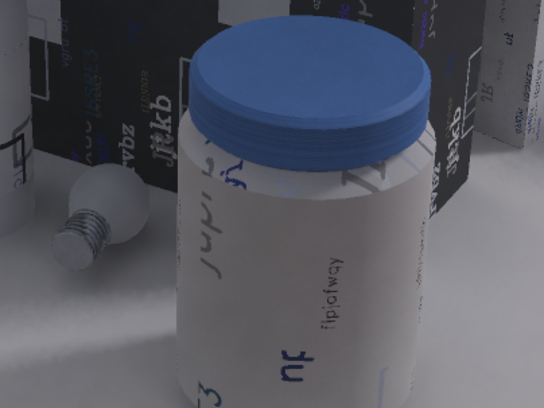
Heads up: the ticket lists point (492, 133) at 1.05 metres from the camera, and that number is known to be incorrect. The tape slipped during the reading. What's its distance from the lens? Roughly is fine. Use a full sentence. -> The depth of point (492, 133) is 0.64 metres.
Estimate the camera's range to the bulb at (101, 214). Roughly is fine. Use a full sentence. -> The distance between the lens and the bulb at (101, 214) is 0.55 metres.
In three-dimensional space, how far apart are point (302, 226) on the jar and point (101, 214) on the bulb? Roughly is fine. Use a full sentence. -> In the real scene, point (302, 226) on the jar and point (101, 214) on the bulb are separated by 0.12 metres, point to point.
